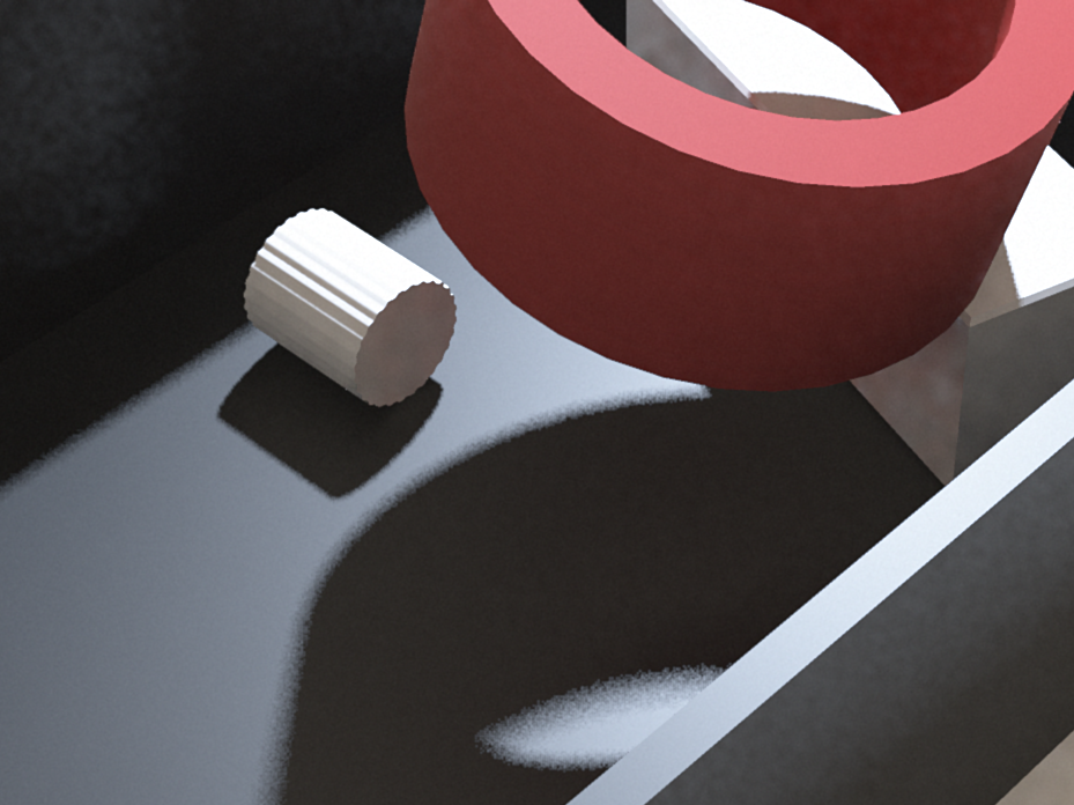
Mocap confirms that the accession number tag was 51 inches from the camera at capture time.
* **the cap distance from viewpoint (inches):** 19.4
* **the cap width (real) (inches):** 1
